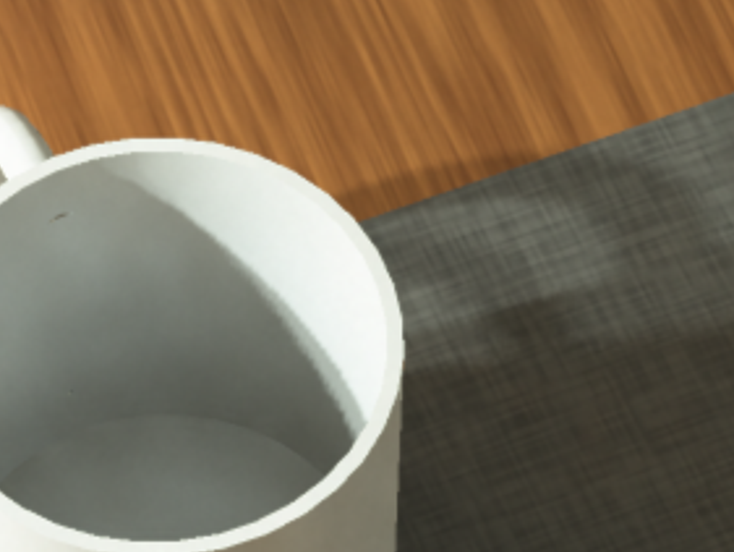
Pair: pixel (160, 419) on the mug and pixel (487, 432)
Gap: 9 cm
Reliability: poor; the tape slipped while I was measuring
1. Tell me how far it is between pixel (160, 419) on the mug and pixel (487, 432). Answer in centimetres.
7 cm.
